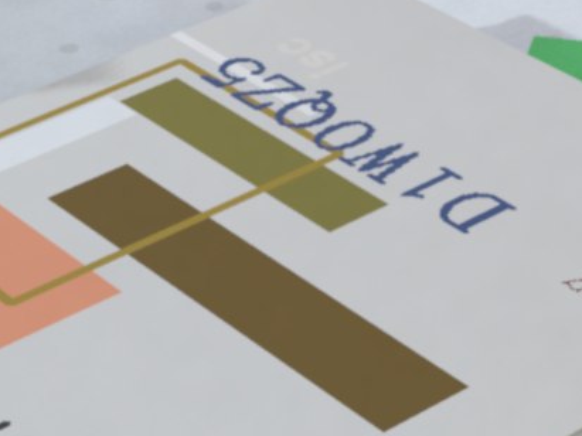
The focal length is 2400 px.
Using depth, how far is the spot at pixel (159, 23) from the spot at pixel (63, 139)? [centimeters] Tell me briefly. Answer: Roughly 7.4cm.
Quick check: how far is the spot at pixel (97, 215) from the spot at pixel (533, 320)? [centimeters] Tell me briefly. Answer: 7.3cm
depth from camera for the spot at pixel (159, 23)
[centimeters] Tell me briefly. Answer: Looks like 46.9cm.
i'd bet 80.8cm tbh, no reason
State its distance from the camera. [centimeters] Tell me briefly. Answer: Estimated at 46.9cm.
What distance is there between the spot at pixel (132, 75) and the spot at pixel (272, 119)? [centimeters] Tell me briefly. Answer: Somewhere around 3cm.
